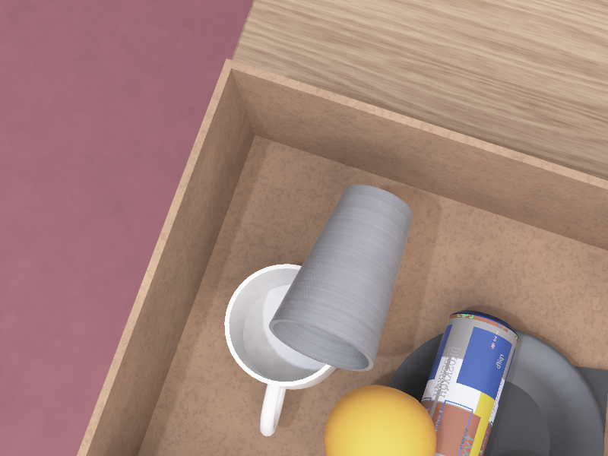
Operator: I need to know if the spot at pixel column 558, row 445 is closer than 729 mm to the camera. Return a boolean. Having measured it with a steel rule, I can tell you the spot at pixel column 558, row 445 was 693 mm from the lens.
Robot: True
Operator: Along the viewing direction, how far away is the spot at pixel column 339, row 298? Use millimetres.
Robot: 587 mm
